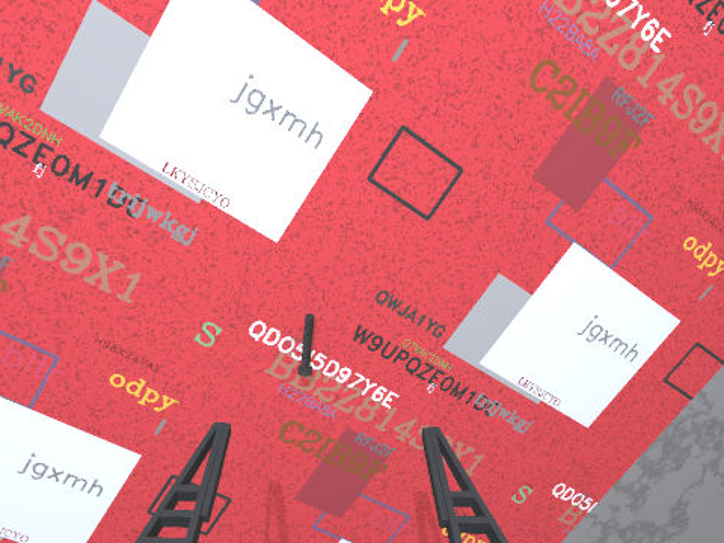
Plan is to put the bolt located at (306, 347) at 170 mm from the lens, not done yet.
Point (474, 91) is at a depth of 174 mm.
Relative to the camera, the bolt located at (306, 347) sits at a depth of 188 mm.
